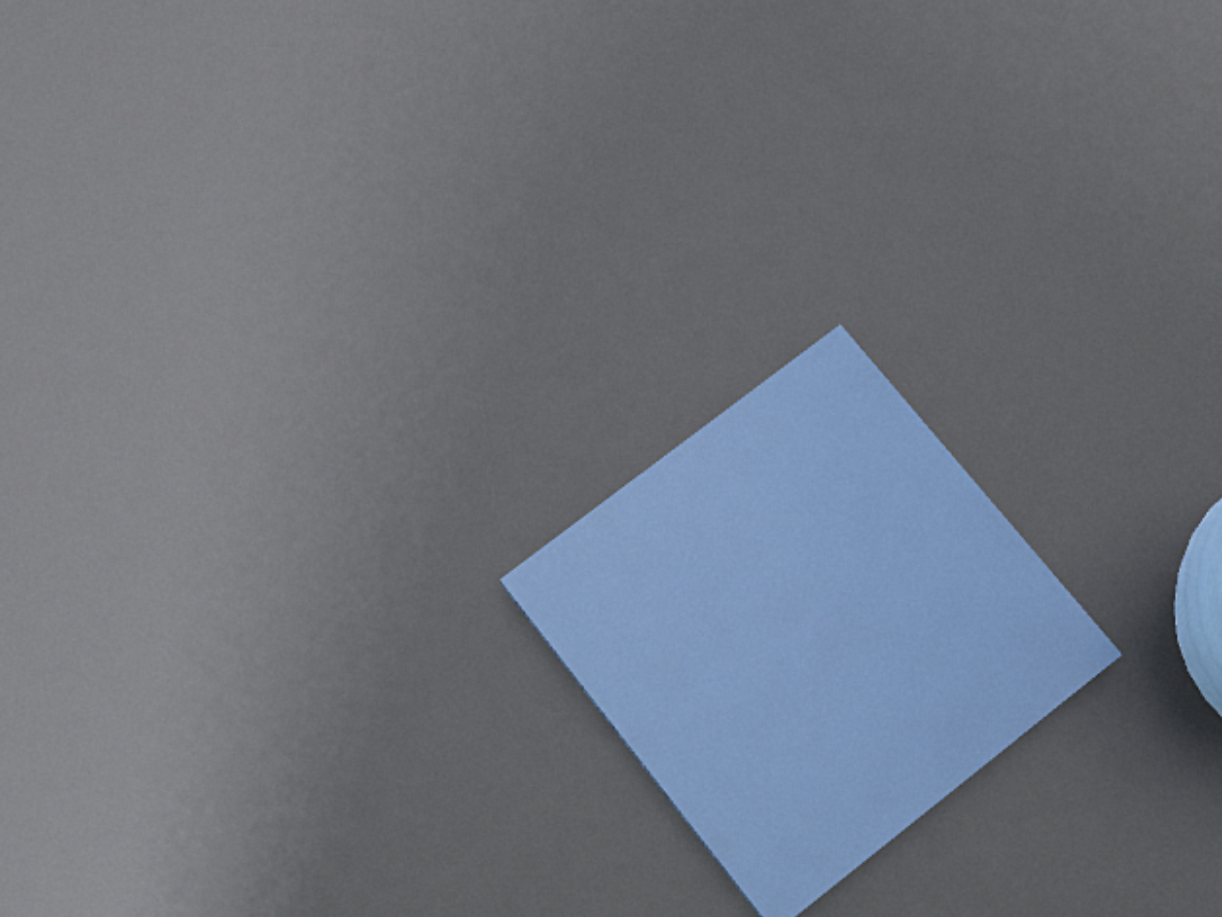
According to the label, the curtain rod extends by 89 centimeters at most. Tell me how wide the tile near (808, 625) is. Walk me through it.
Distance from the camera ≈ 20.2 cm
Opposite edges: (637, 756), (979, 489)
Size in the image = sqrt((979 - 637)^2 + (756 - 489)^2) = 434 px
Focal length ≈ 1660 px
Physical size = distance from the camera * size in the image / focal length = 20.2 * 434 / 1660 = 5.3 cm
